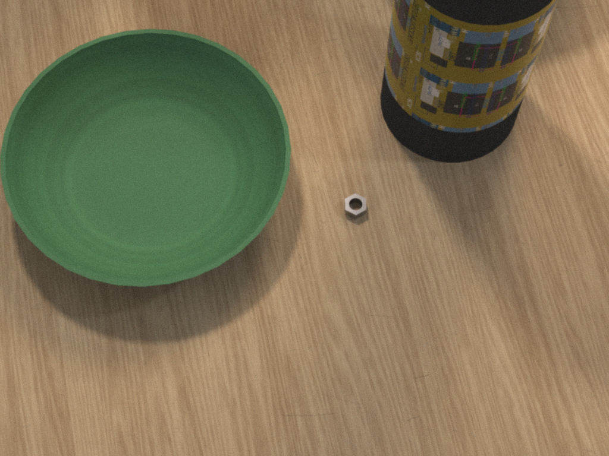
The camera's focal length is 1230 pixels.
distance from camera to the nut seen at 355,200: 75.6cm
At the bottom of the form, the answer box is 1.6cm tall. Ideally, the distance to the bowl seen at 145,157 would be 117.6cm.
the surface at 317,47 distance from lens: 80.4cm
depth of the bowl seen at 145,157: 76.5cm
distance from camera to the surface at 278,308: 73cm
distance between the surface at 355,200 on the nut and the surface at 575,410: 18.1cm
